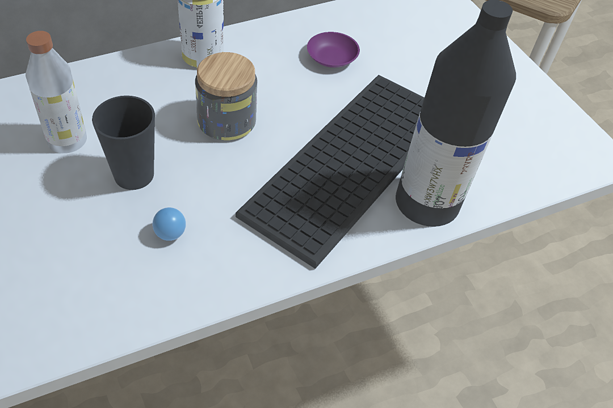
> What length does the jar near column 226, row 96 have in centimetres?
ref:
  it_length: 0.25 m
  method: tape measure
25 centimetres
